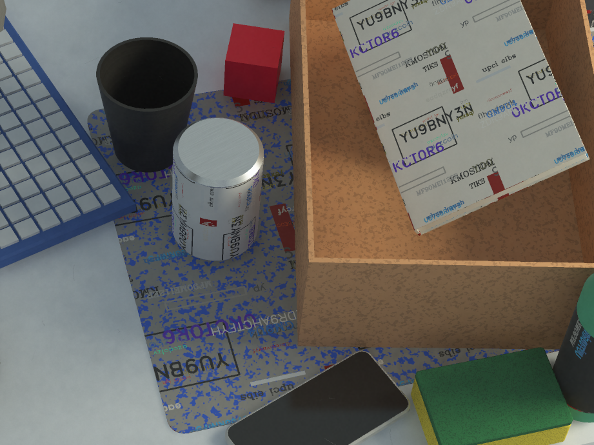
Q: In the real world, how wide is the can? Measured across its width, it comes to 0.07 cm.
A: That 0.07 cm doesn't fit this picture. I'd estimate 0.07 meters.
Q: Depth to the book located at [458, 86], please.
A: About 1.31 meters from the camera.
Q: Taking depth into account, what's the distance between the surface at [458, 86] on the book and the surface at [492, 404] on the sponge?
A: Around 0.27 meters.
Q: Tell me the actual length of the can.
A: Maybe 0.13 meters.
